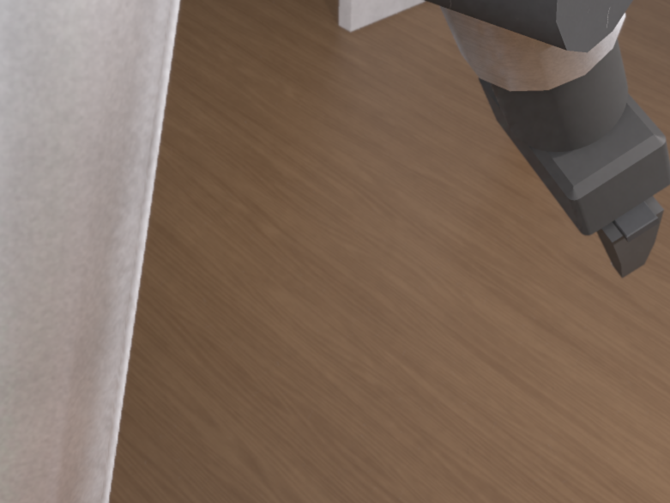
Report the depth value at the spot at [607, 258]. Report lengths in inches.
approximately 78.5 inches
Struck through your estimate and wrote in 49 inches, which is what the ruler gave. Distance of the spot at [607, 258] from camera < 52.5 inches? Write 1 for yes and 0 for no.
1
